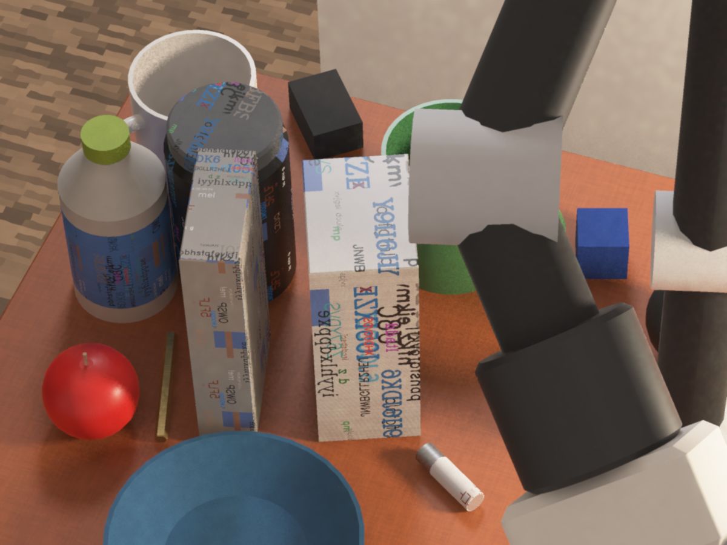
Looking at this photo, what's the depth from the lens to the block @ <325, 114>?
about 187.2 centimetres
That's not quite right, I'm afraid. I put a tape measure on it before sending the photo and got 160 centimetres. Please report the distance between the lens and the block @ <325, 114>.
160 centimetres
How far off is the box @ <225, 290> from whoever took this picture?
about 137.7 centimetres
